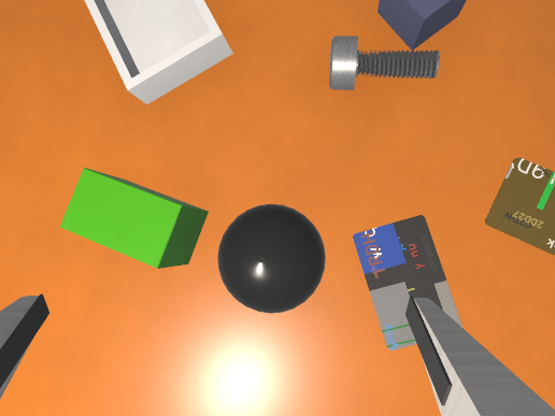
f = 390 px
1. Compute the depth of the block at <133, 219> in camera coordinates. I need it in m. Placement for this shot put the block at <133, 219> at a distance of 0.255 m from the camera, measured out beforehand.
0.255
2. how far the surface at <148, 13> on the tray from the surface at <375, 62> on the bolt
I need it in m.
0.198
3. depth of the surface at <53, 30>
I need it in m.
0.341
